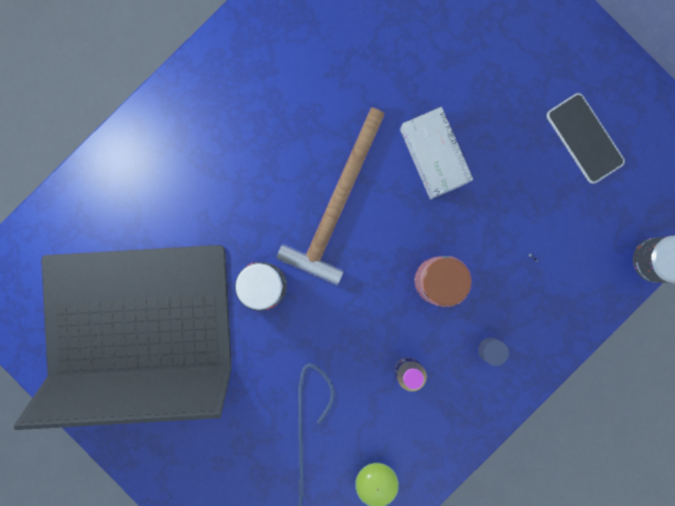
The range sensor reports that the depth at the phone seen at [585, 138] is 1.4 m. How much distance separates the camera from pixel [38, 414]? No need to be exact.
around 1.3 m

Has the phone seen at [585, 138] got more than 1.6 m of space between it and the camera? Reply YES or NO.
NO

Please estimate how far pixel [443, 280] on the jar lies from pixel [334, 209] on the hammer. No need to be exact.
around 0.2 m

